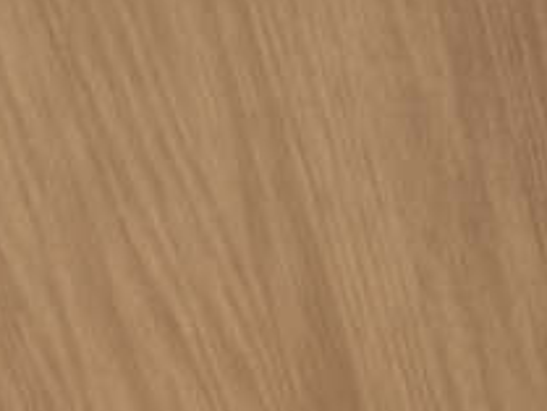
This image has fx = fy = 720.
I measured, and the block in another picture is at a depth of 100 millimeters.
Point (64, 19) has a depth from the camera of 202 millimeters.
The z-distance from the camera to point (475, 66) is 197 millimeters.
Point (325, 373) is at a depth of 200 millimeters.
